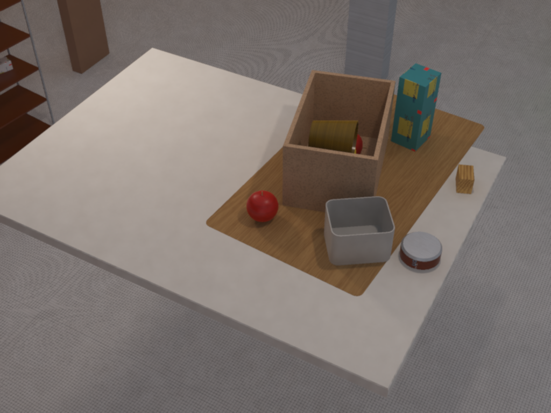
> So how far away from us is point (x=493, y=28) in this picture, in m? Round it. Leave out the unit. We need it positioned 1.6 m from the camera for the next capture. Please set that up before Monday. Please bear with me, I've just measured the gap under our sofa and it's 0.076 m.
3.8
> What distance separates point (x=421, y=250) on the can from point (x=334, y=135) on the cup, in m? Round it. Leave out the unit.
0.3
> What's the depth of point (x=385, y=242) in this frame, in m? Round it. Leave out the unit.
1.5
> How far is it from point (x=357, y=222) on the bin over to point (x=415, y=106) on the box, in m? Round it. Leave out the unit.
0.3
